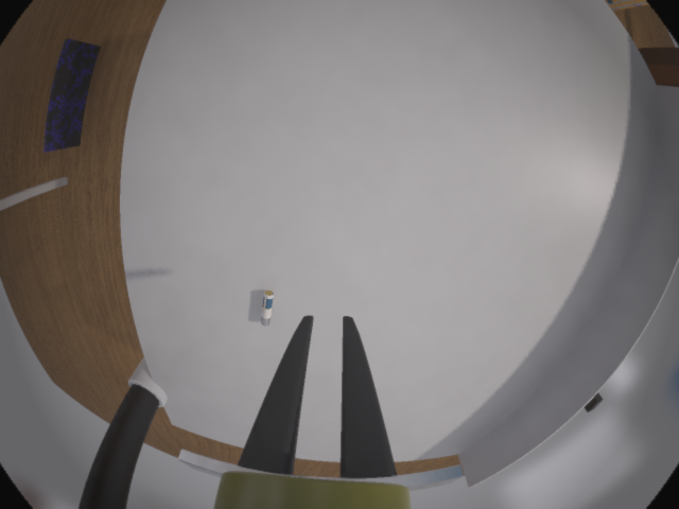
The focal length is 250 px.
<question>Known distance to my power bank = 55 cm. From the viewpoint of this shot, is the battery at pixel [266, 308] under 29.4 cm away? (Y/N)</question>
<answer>Y</answer>
